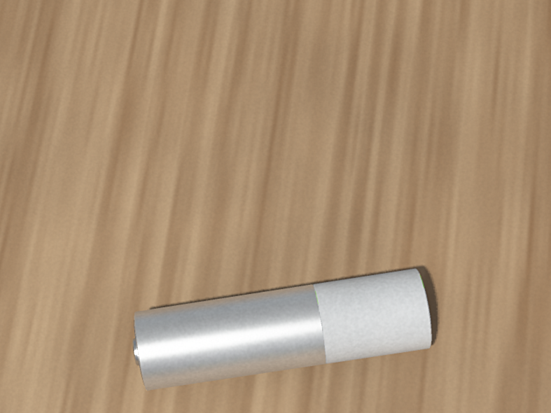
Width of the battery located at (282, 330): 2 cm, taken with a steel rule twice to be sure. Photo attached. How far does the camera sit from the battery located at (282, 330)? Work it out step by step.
Actual span = 2.0 cm (from the question)
Endpoints: (275, 290), (287, 368)
Span in the image = √((287 - 275)² + (368 - 290)²) = 79 px
Focal length ≈ 1240 px
Depth = focal length × actual span / span in the image = 1240 × 2.0 / 79 = 31.4 cm
